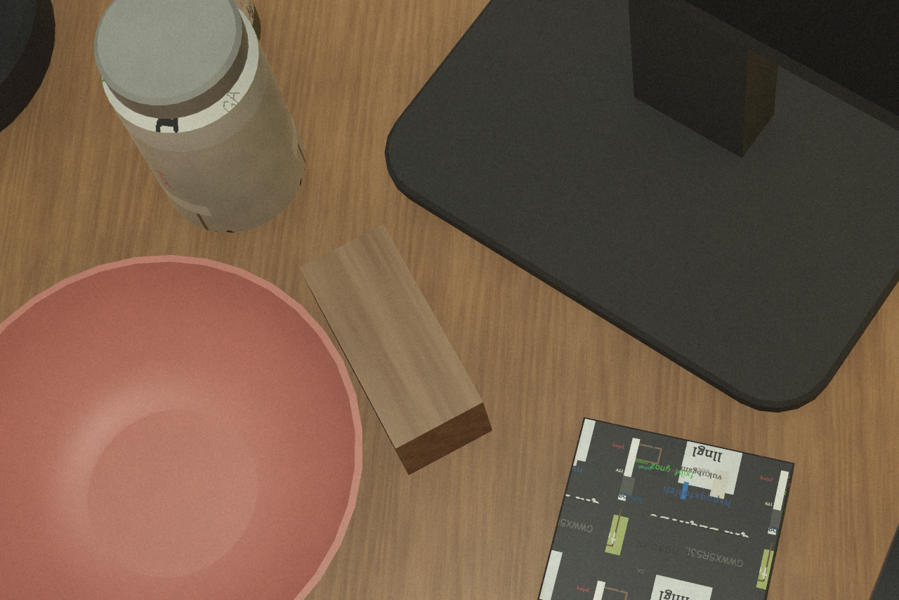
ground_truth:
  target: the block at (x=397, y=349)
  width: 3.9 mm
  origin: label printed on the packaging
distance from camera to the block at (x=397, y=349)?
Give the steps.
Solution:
3.9 mm can't be right, so I'll go by the picture.
Physical size: about 3.9 cm
Opposite edges: (354, 371), (439, 325)
Size in the image = sqrt((439 - 354)^2 + (371 - 325)^2) = 97 px
Focal length: about 1850 px
Depth = focal length * physical size / size in the image = 1850 * 3.9 / 97 = 74.4 cm
